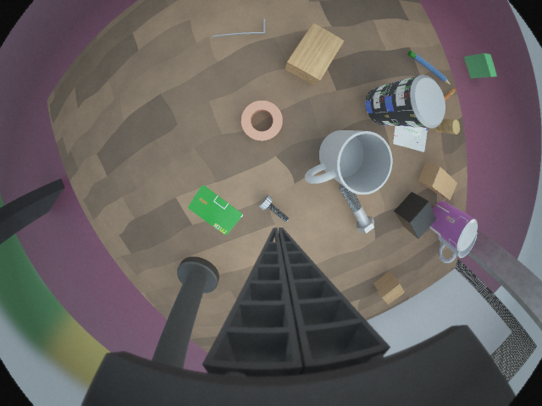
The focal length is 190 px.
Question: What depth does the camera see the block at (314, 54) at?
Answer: 20.7 centimeters.

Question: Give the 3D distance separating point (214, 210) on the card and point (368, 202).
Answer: 27.5 centimeters.

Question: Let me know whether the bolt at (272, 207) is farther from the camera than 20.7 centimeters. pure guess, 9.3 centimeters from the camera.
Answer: Yes.

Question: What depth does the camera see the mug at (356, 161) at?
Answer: 29.3 centimeters.

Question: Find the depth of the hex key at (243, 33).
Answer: 21.6 centimeters.

